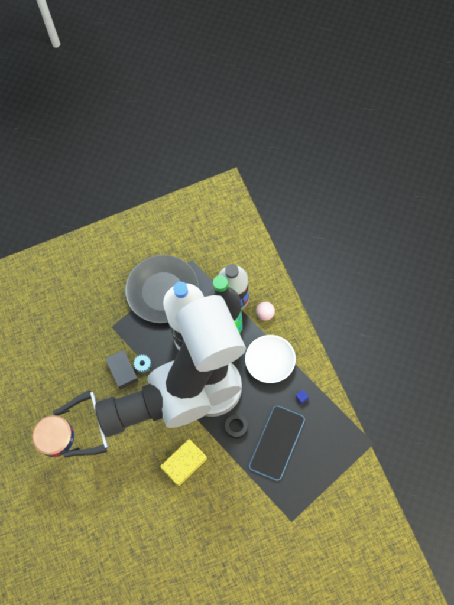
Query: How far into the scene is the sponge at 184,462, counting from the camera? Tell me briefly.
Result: The distance between the lens and the sponge at 184,462 is 204cm.
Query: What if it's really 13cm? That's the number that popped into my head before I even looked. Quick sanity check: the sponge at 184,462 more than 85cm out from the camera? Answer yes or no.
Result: Yes.
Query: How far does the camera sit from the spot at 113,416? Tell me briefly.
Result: Along the camera's viewing axis, the spot at 113,416 is 193cm out.
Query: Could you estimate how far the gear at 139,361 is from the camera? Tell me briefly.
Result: The camera is separated from the gear at 139,361 by 215cm.
